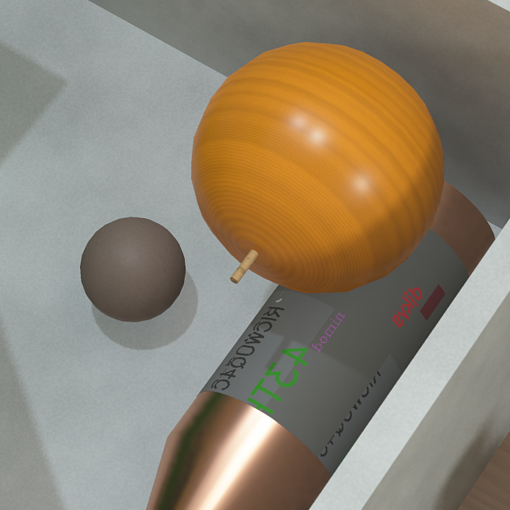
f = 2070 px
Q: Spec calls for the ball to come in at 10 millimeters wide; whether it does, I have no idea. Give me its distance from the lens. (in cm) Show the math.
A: Actual span ≈ 3.1 cm
Opposite edges: (80, 269), (185, 269)
Span in the image = 185 − 80 = 105 px
Depth = focal length × actual span / span in the image = 2070 × 3.1 / 105 = 61.1 cm
